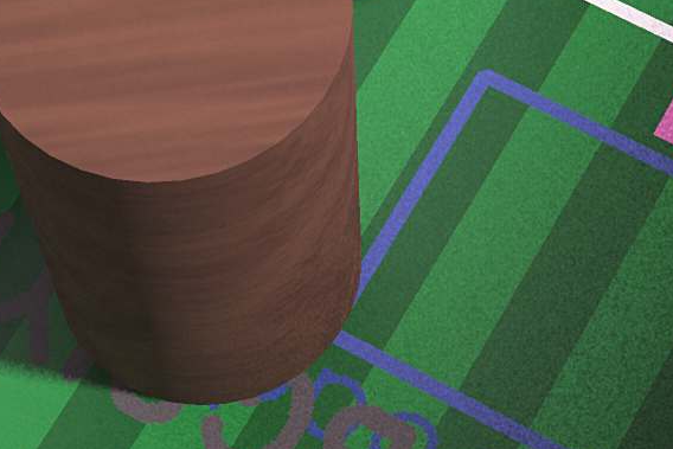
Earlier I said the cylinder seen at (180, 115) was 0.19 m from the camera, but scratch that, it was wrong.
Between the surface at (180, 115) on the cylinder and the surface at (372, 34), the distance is 0.08 m.
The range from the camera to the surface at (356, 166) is 0.27 m.
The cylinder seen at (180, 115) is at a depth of 0.24 m.
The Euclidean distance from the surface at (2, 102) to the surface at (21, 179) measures 0.02 m.
